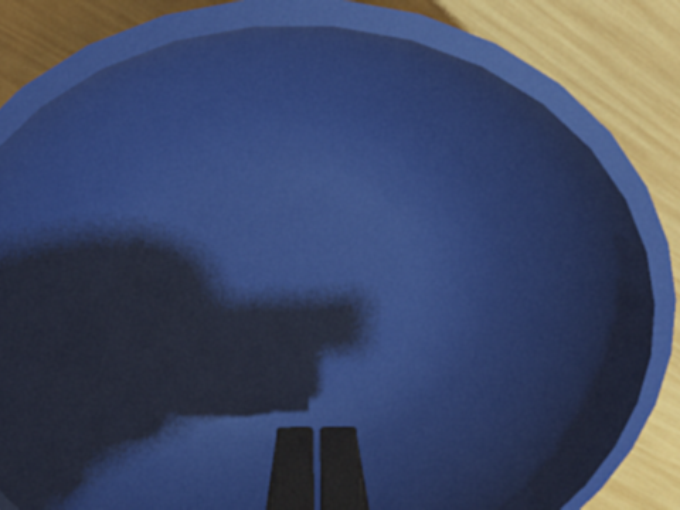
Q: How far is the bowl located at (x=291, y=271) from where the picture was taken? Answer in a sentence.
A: The camera sees the bowl located at (x=291, y=271) at a depth of 135 millimeters.
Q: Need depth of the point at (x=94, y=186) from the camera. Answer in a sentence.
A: The camera sees the point at (x=94, y=186) at a depth of 117 millimeters.
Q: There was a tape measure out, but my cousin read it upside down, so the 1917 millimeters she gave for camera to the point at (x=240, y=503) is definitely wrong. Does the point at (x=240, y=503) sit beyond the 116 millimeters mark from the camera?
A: Yes.
